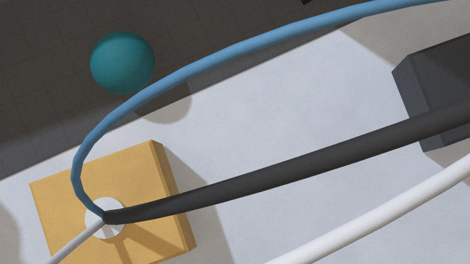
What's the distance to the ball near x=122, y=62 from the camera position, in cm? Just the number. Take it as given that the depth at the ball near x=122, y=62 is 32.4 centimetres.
32.4
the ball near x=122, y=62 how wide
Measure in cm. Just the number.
3.4
